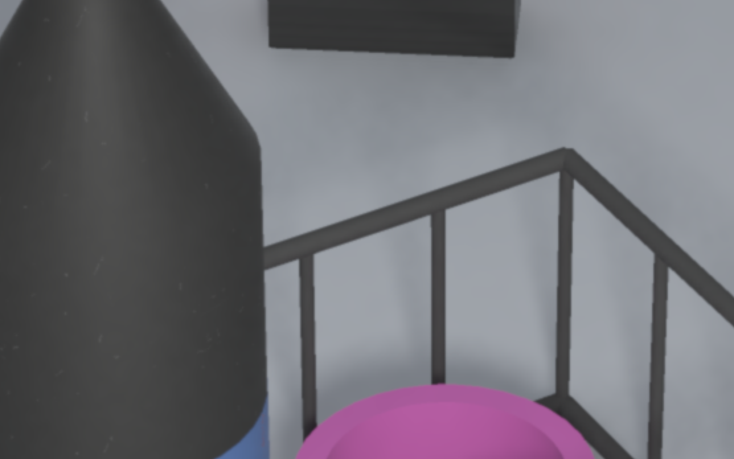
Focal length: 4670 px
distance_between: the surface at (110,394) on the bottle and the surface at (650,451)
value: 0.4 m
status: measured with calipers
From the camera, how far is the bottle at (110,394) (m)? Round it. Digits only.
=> 1.7
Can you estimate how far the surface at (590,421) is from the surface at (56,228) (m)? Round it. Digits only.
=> 0.5
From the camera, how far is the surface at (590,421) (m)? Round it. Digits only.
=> 2.1
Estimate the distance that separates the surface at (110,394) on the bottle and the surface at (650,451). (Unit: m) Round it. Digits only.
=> 0.4
